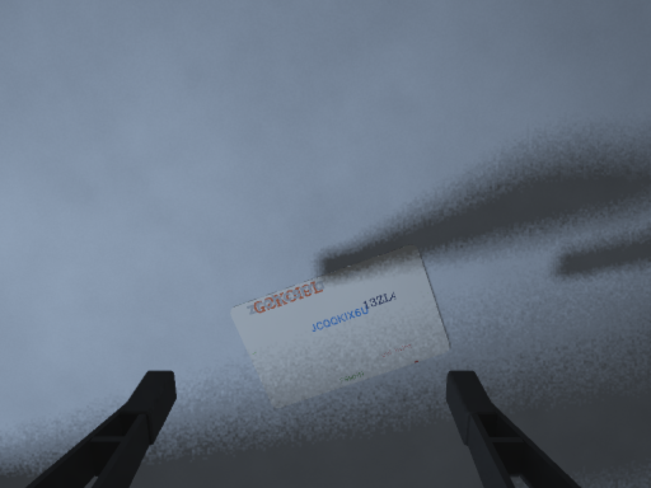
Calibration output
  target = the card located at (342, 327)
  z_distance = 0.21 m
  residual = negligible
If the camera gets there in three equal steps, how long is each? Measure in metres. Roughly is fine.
0.07 m
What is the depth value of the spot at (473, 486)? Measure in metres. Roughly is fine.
0.23 m
